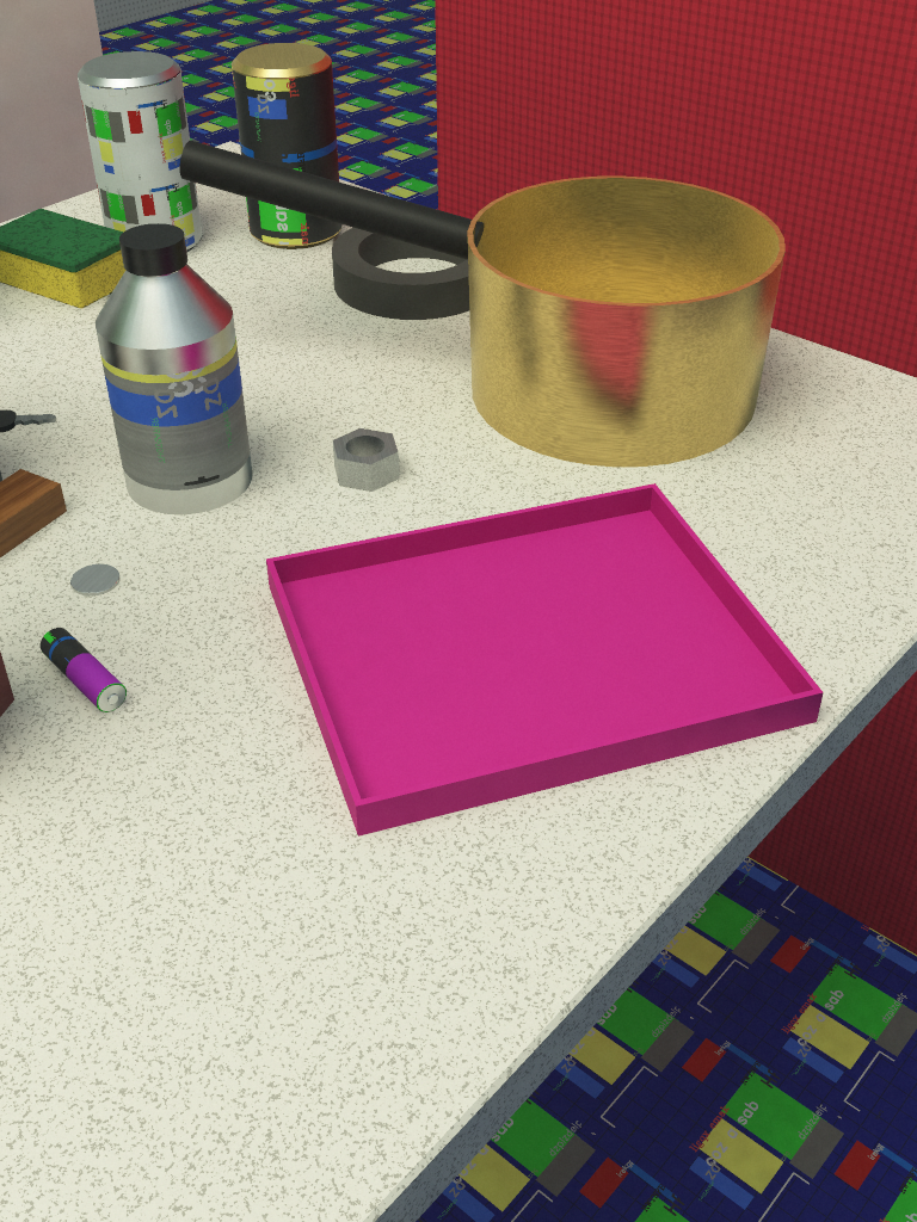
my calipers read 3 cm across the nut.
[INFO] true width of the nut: 3 cm
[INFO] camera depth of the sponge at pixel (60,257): 77 cm
